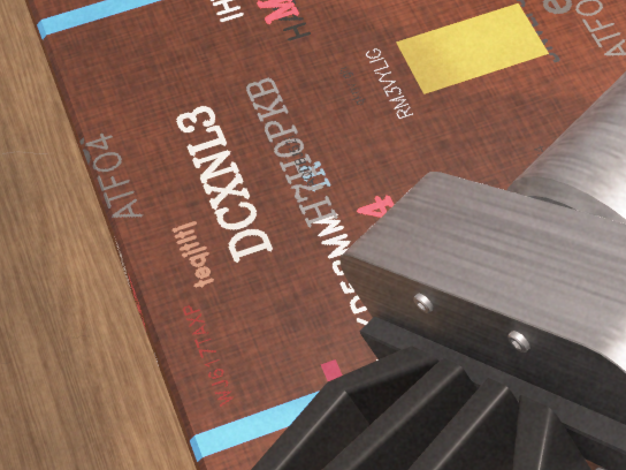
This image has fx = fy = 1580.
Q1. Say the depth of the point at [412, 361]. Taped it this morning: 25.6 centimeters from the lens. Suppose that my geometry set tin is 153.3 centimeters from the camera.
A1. 25.6 centimeters

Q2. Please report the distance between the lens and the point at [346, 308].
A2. about 38.1 centimeters

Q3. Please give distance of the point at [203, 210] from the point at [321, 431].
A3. about 15 centimeters

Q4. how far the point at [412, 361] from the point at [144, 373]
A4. about 76.3 centimeters

